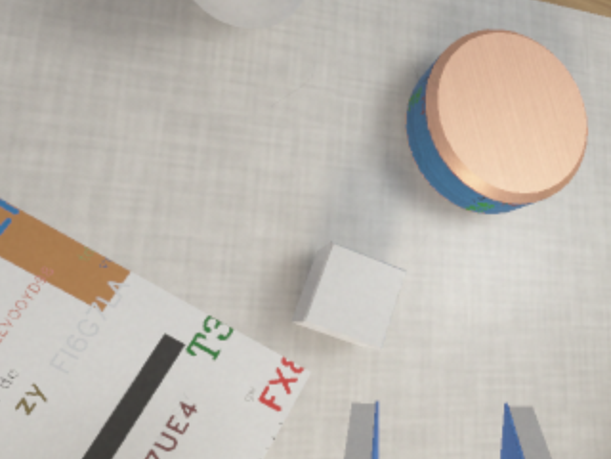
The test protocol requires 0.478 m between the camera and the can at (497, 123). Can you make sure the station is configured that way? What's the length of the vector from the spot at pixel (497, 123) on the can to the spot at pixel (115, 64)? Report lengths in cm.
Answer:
Estimated: 16.8 cm.
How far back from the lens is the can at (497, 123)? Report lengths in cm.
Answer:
Roughly 23.2 cm from the viewpoint.
